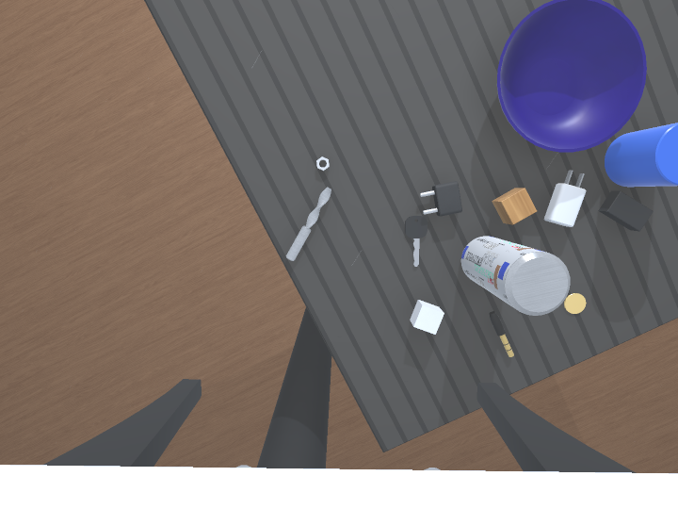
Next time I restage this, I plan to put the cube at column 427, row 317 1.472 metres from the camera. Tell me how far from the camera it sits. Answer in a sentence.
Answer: The distance from the camera to the cube at column 427, row 317 is 0.454 metres.
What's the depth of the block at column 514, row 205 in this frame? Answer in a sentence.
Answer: Measured from the camera, the block at column 514, row 205 is 0.435 metres away.
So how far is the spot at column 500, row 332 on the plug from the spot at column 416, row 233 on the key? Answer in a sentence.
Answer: The distance from the spot at column 500, row 332 on the plug to the spot at column 416, row 233 on the key is 0.146 metres.
